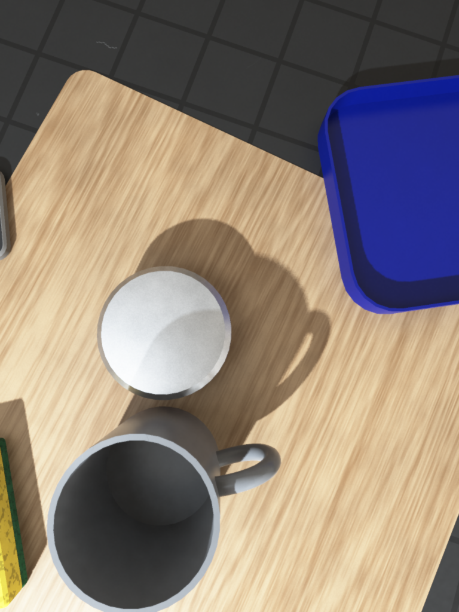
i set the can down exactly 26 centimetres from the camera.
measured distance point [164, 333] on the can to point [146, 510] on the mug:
13.6 centimetres.
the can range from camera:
26 centimetres.
